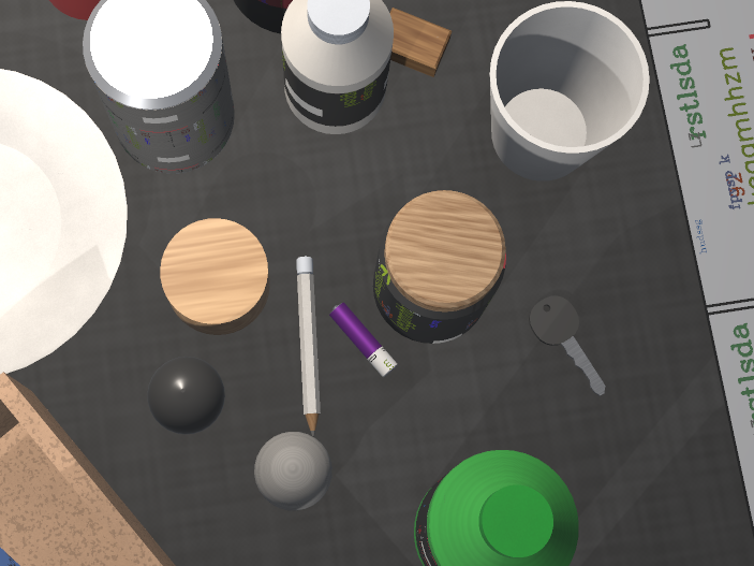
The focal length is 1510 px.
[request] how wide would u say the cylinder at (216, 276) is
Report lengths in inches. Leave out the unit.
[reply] 2.2
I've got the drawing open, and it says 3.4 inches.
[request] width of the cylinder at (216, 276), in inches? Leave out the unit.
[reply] 3.4
